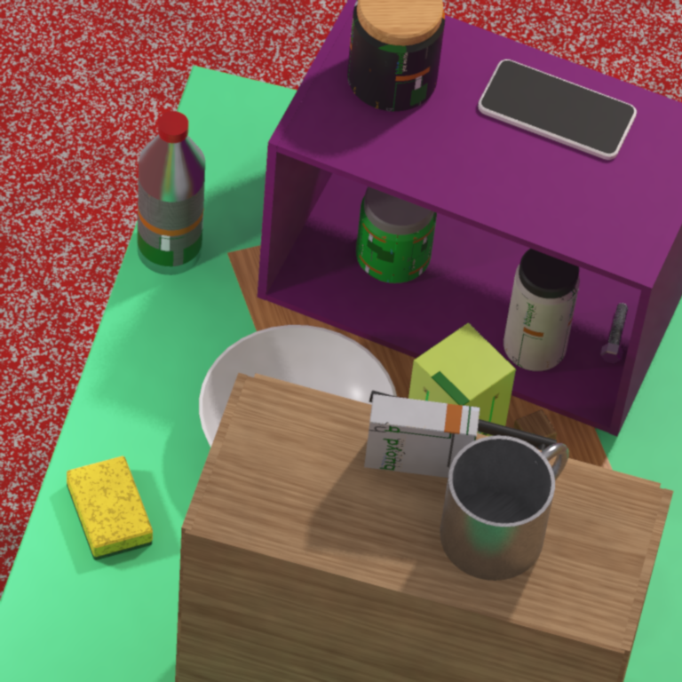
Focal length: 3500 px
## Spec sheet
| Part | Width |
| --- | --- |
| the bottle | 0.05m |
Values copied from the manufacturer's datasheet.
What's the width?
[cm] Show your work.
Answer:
Physical size = 5.0 cm, as given
So the width is 5.0 cm.
